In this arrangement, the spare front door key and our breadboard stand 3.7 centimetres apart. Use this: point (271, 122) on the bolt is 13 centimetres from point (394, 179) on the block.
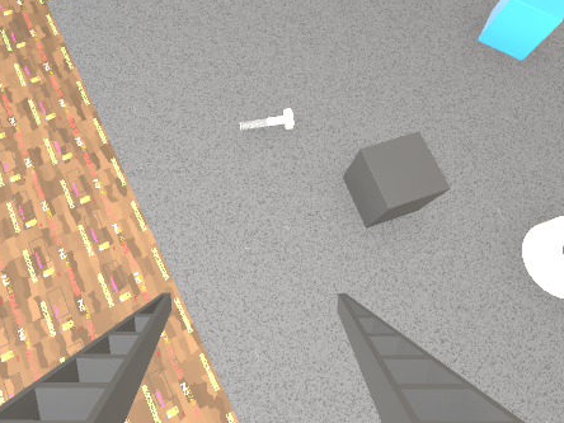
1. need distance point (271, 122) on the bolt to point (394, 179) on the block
13 centimetres
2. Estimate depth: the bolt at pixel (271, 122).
33.6 centimetres
